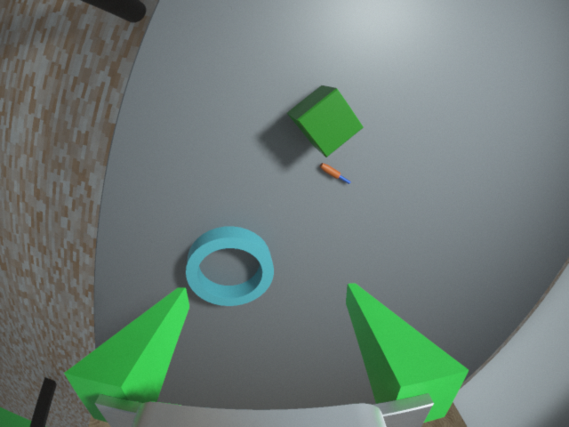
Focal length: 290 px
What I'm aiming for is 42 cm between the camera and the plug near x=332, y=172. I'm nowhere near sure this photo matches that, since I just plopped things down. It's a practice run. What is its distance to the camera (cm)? ~30.7 cm.
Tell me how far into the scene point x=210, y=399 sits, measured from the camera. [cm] ~50.2 cm.
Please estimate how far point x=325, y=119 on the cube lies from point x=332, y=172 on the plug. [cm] ~7.7 cm.
